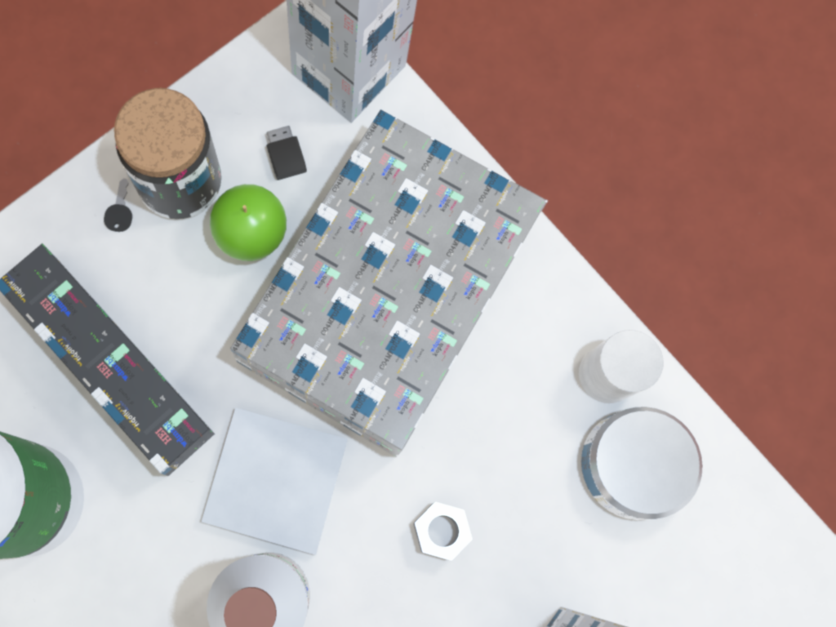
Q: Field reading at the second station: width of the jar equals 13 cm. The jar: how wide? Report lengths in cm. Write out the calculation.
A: True span ≈ 13.0 cm, as given
There's nothing to calculate: the width is 13.0 cm.
